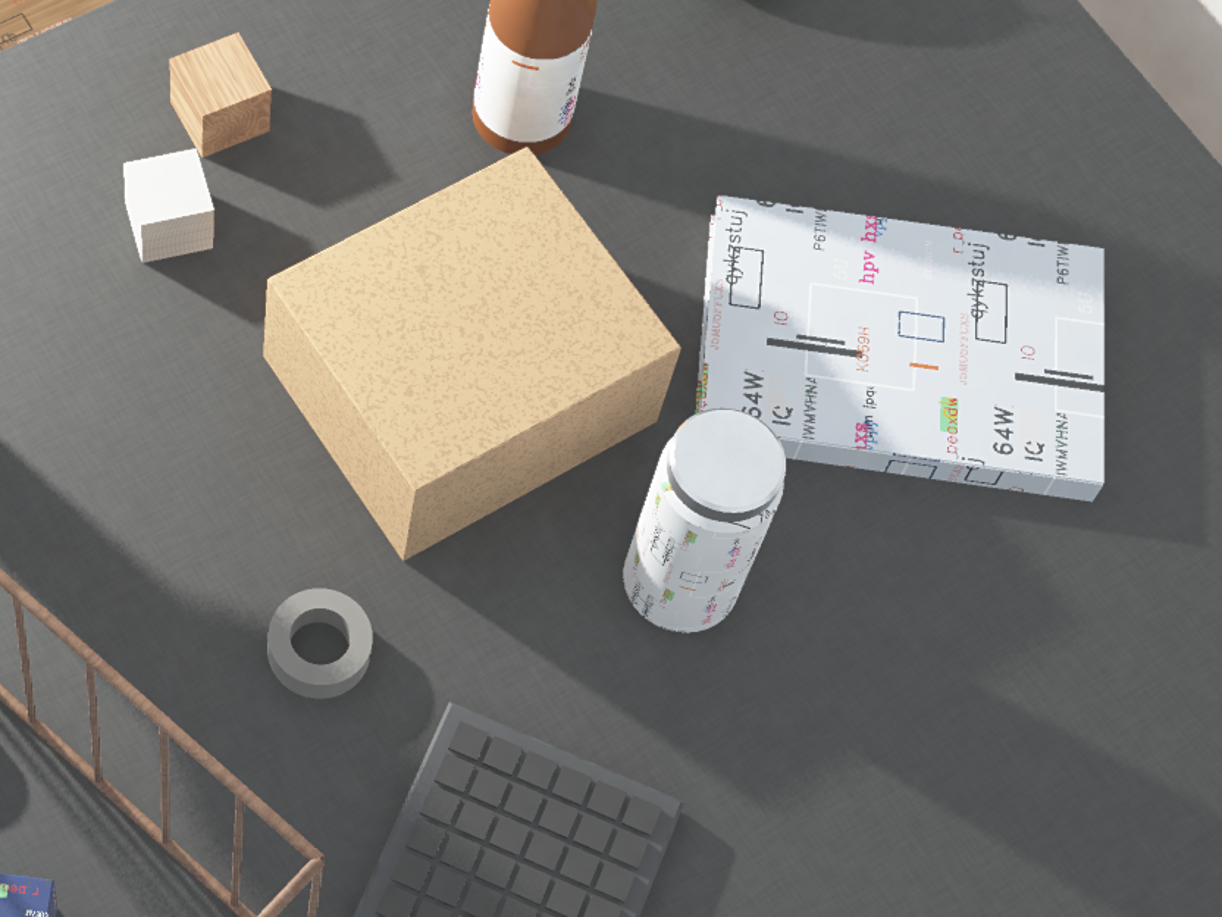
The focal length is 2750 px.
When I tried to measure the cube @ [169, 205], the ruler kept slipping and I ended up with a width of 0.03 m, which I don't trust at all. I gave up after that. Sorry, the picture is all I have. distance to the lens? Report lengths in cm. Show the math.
Physical size ≈ 4.6 cm
Opposite edges: (128, 214), (208, 197)
Apparent size = √((208 − 128)² + (214 − 197)²) = 82 px
Distance from the camera = focal length × physical size ÷ apparent size = 2750 × 4.6 ÷ 82 = 154.3 cm
